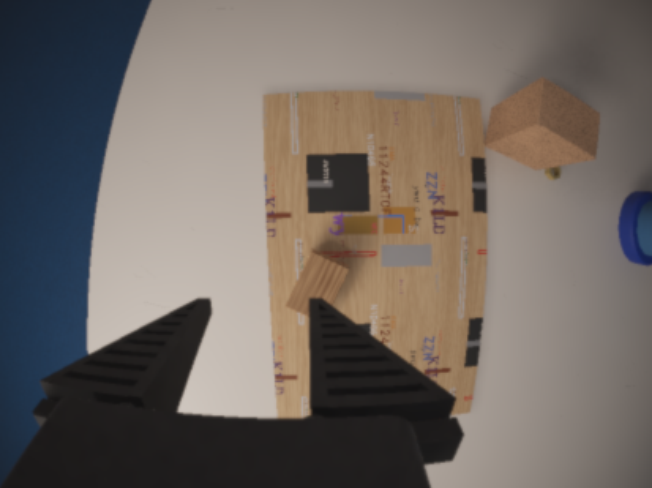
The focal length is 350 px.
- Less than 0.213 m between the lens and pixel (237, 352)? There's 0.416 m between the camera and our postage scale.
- No
